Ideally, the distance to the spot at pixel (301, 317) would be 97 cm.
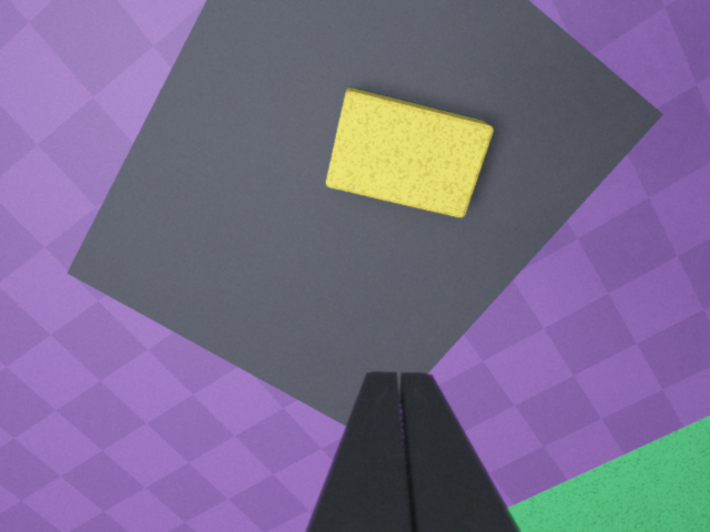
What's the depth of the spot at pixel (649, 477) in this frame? 135.2 cm
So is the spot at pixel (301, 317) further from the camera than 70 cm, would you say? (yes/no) no
